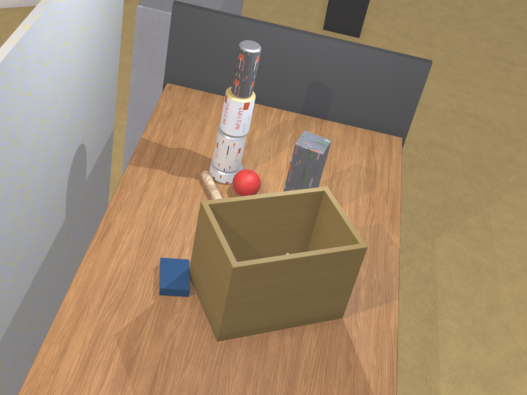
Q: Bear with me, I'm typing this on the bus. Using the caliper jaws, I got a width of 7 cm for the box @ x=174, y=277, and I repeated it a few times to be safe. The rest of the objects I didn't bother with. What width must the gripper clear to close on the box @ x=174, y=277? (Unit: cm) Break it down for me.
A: Actual size = 7.0 cm, as given
Answer: 7.0 cm
